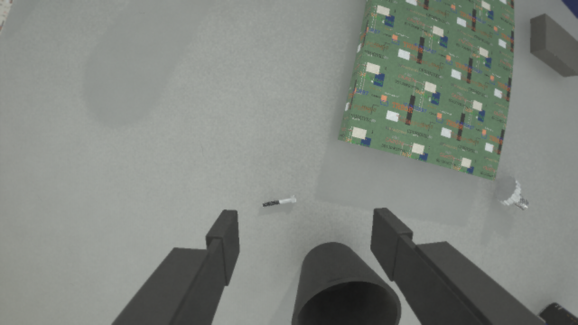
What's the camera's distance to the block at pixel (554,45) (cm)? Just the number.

19.3

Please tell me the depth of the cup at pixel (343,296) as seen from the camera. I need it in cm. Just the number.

23.1

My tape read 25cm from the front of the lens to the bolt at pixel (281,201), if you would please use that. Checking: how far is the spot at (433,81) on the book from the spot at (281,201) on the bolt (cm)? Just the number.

17.2

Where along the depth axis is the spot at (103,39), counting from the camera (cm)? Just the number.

23.3

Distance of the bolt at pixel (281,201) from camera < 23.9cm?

No

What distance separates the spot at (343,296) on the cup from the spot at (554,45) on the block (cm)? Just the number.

37.7

